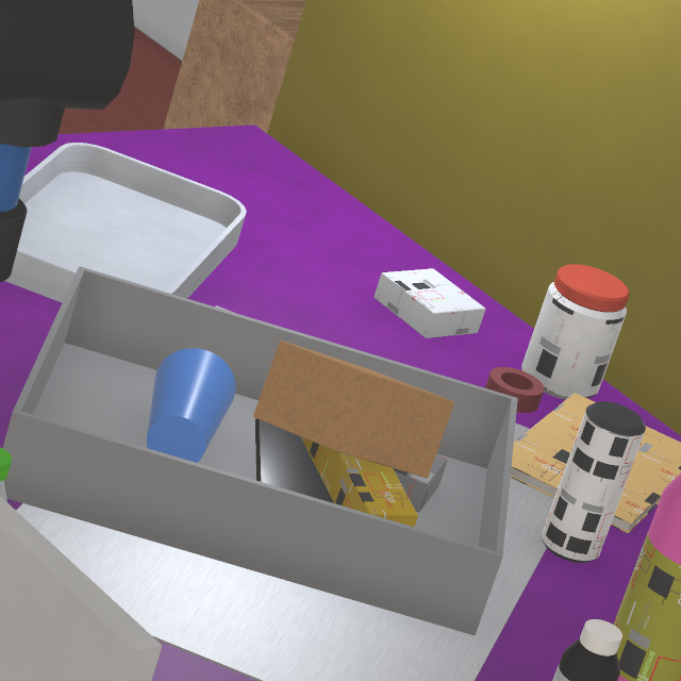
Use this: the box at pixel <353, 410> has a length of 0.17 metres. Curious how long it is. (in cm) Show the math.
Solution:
Real span = 17.0 cm (given)
So the length is 17.0 cm.
